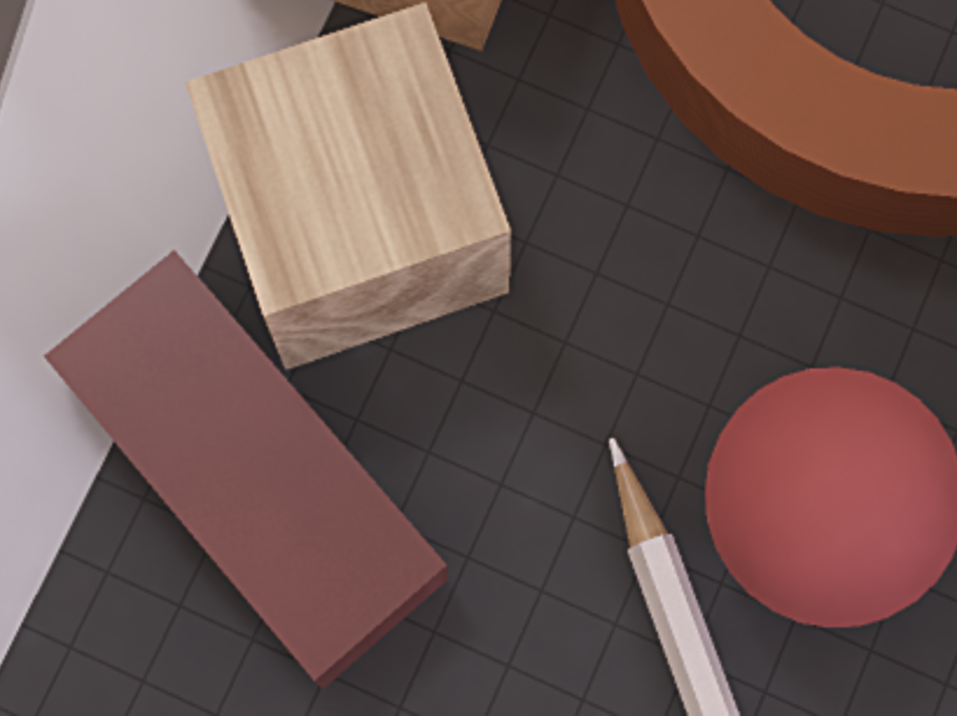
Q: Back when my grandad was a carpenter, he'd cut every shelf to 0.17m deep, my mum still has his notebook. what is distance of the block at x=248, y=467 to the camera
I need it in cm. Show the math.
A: Actual size ≈ 6.8 cm
Edge pixels: (111, 302), (387, 631)
Apparent size = √((387 − 111)² + (631 − 302)²) = 429 px
Focal length ≈ 2340 px
Depth = focal length × actual size ÷ apparent size = 2340 × 6.8 ÷ 429 = 37.1 cm
